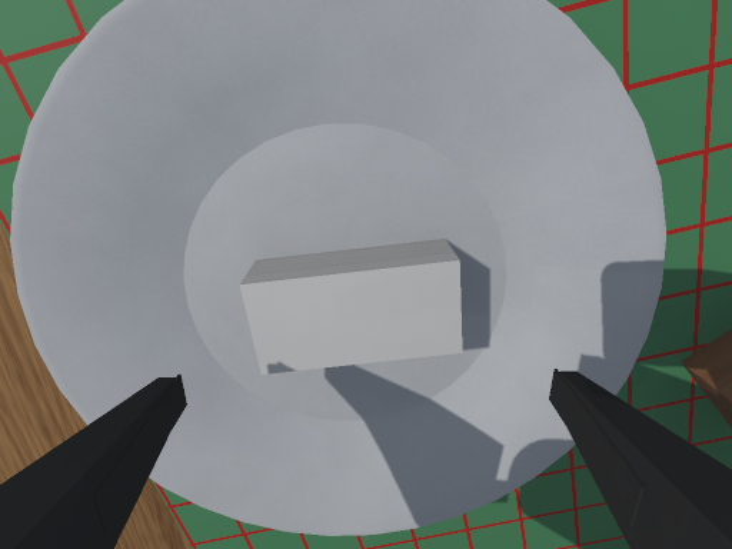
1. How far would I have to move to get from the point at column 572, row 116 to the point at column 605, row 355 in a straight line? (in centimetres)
8.5 centimeters
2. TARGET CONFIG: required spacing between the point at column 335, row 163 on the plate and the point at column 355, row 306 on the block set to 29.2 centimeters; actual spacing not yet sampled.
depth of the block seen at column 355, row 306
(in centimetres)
13.3 centimeters
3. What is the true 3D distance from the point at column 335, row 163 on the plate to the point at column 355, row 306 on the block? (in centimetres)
4.8 centimeters
